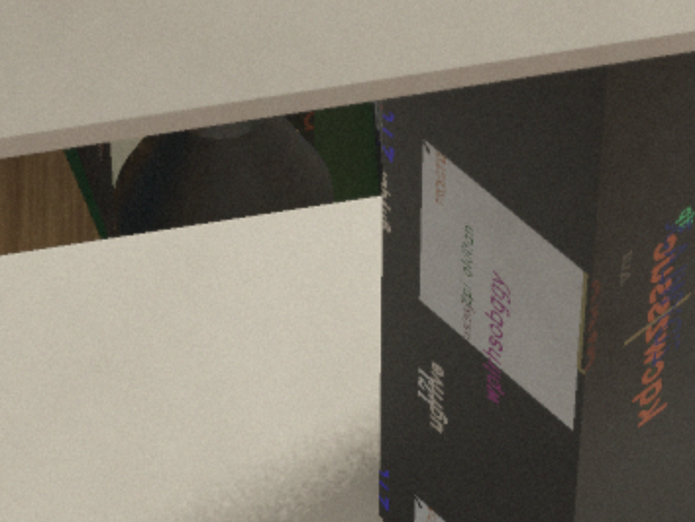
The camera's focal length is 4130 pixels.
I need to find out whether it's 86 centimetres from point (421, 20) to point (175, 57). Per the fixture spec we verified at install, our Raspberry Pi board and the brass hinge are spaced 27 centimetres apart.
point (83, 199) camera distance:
131.6 centimetres.
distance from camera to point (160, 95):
68.7 centimetres.
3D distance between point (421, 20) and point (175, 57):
4.2 centimetres.
